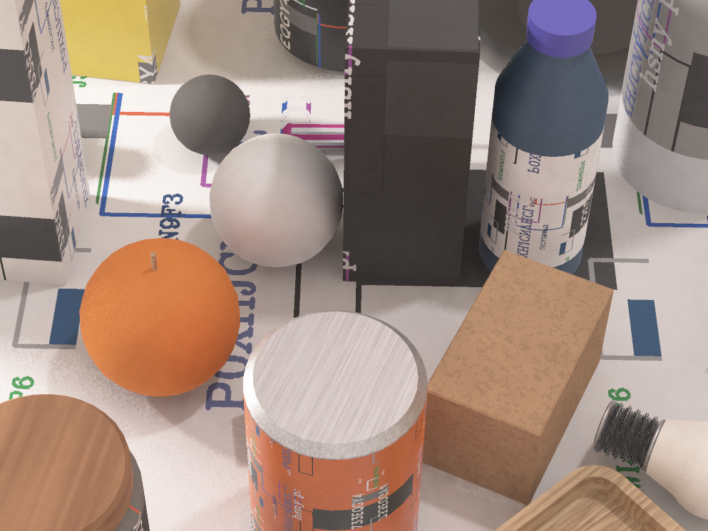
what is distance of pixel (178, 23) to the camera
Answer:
around 97.4 cm
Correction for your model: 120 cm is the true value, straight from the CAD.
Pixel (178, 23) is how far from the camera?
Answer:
120 cm
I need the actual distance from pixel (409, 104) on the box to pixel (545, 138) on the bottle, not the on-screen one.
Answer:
around 8.1 cm
